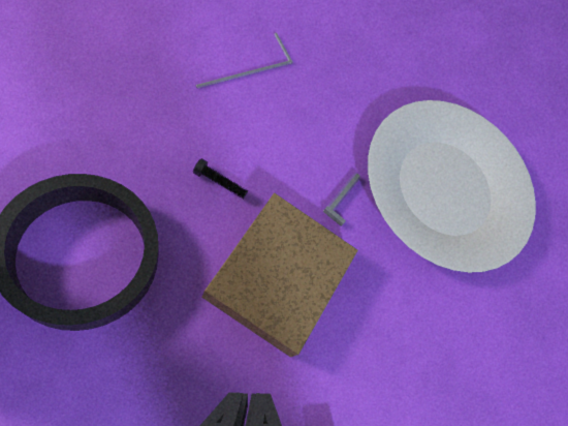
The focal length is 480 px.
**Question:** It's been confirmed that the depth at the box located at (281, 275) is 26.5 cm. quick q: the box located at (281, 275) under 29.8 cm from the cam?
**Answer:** Yes

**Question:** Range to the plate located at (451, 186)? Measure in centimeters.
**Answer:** 33.5 cm

